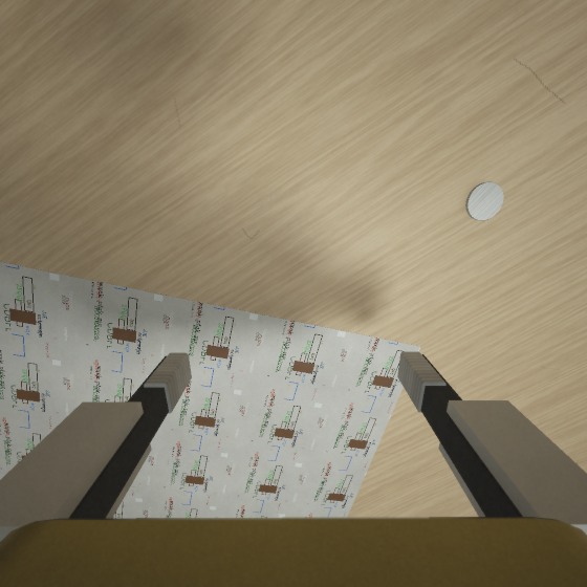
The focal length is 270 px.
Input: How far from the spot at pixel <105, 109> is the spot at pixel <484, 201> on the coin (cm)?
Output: 20.5 centimeters
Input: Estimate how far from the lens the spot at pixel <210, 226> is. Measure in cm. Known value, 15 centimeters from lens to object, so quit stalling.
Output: 15 centimeters
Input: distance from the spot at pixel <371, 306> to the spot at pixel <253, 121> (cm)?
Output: 12.2 centimeters
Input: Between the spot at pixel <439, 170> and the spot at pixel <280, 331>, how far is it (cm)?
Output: 12.9 centimeters
